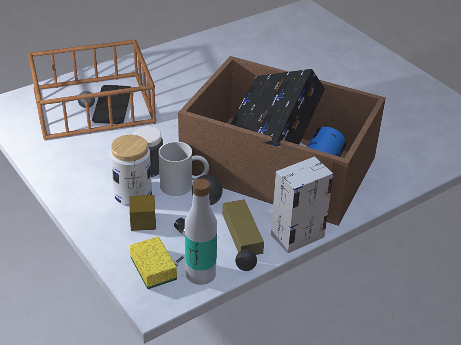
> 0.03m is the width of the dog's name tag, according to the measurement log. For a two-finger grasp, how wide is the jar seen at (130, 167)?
Roughly 0.08m.
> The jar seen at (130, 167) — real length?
Roughly 0.13m.
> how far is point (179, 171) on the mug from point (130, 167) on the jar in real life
Roughly 0.11m.
